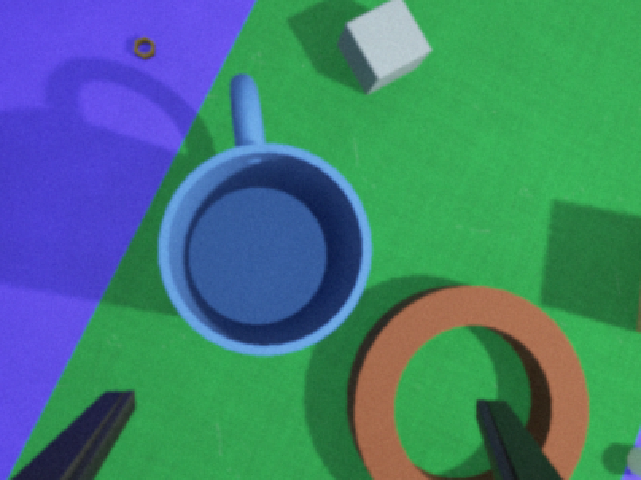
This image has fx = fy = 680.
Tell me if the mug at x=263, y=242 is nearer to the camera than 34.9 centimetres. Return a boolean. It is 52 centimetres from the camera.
false
